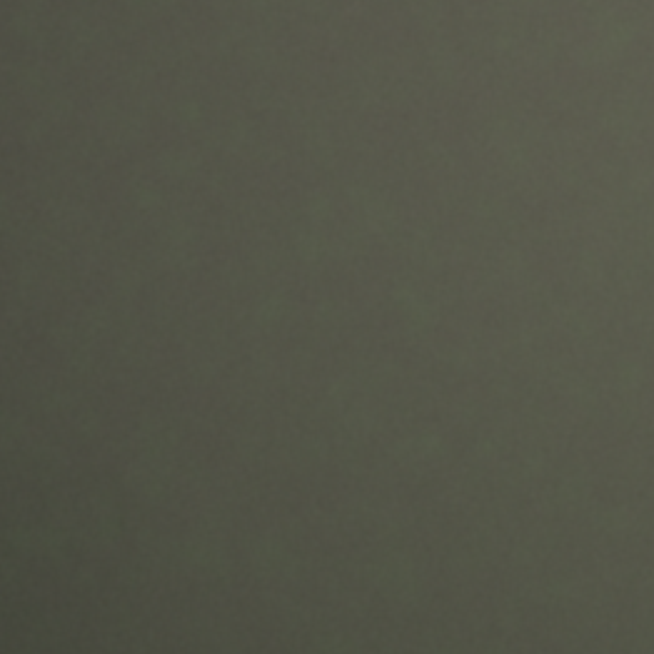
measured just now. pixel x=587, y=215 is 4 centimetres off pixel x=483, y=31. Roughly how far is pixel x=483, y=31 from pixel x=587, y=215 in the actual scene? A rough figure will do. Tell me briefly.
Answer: Straight line: 4 centimetres.
